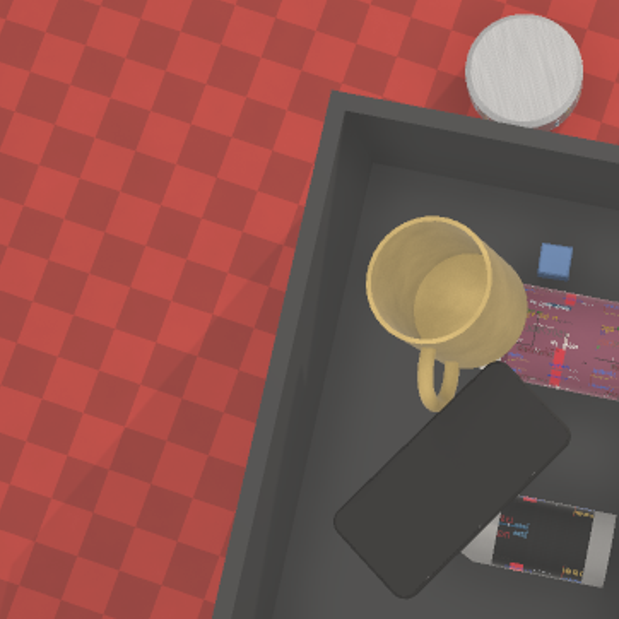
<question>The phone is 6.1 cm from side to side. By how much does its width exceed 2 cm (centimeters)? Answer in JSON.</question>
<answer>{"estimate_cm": 4.1}</answer>
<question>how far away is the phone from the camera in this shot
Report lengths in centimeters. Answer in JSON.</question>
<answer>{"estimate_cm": 93.7}</answer>
